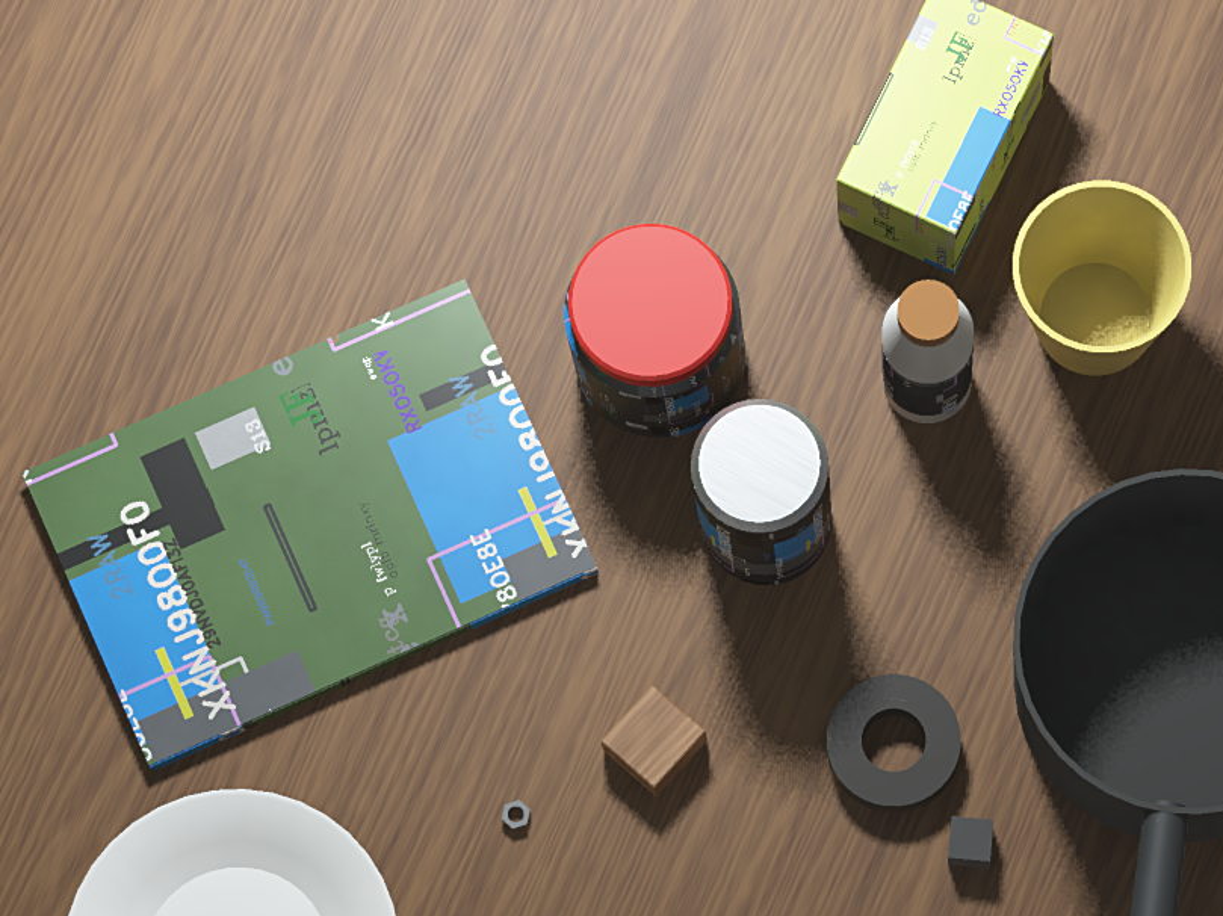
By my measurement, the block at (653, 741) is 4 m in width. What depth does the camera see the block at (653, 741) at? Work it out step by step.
4 m can't be right, so I'll go by the picture.
Real size ≈ 3.8 cm
Endpoints: (626, 715), (682, 766)
Apparent size = √((682 − 626)² + (766 − 715)²) = 76 px
Focal length ≈ 4780 px
Depth = focal length × real size / apparent size = 4780 × 3.8 / 76 = 239.0 cm
